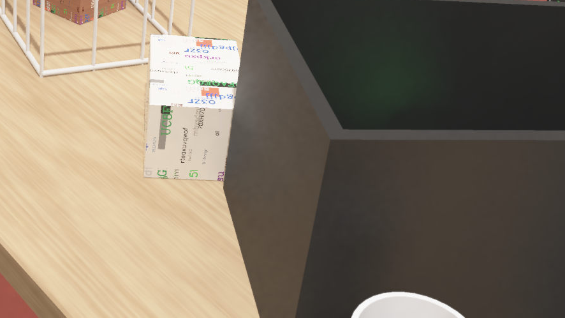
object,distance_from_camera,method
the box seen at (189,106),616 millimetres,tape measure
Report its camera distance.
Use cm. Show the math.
Depth ≈ 61.6 cm (from the question)
No estimate is needed, so the answer is 61.6 cm.
